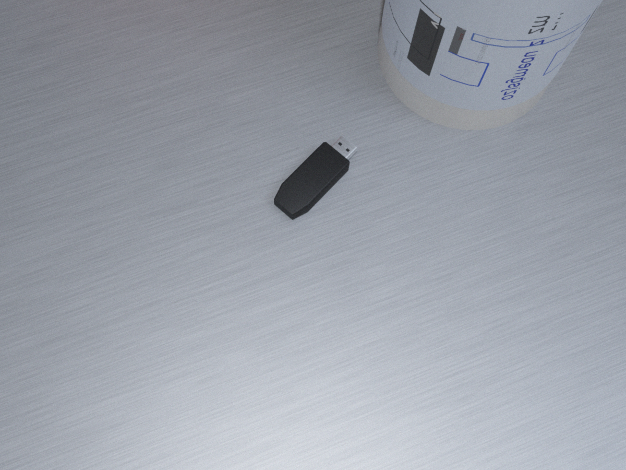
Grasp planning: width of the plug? About 1.4 cm.
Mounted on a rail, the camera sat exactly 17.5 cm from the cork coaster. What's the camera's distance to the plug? About 25.9 cm.
